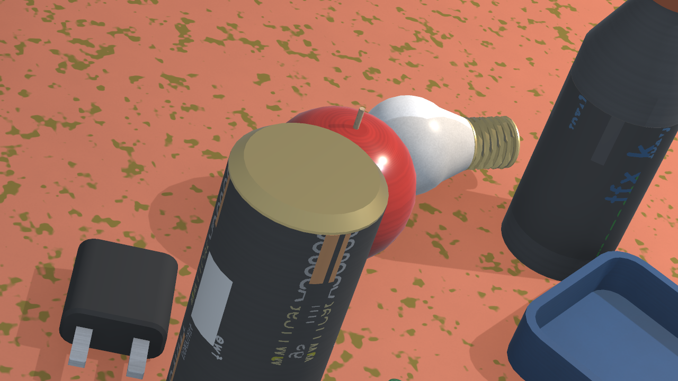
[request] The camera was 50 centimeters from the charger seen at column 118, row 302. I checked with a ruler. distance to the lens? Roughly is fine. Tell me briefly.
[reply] Measured from the camera, the charger seen at column 118, row 302 is 50 centimeters away.
